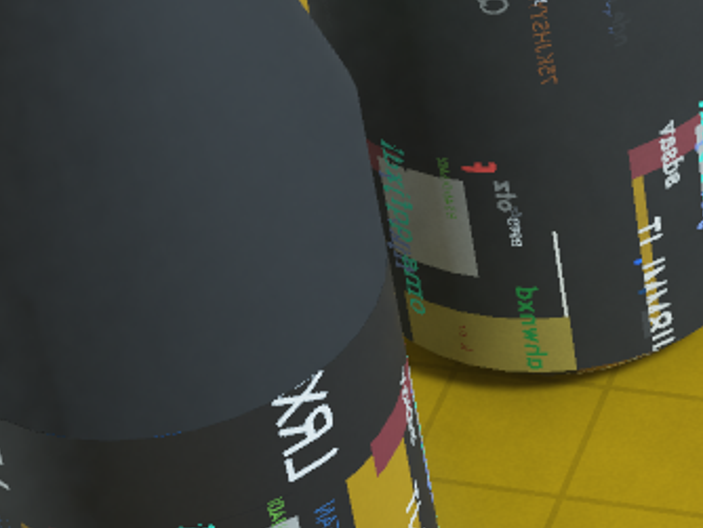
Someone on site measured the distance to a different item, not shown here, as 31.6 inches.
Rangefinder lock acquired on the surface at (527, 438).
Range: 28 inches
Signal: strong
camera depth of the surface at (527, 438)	28 inches
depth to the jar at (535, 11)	25.9 inches
